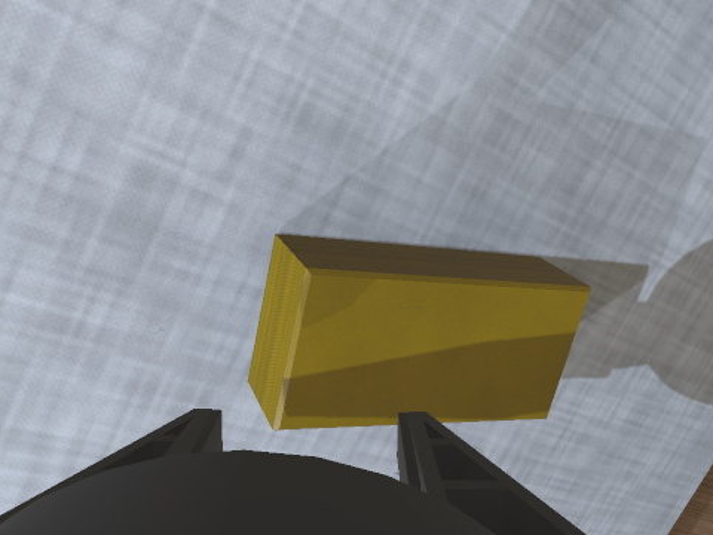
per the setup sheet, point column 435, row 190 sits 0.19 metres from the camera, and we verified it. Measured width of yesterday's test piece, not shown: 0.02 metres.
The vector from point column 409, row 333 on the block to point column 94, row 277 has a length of 0.076 metres.
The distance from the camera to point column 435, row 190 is 0.19 metres.
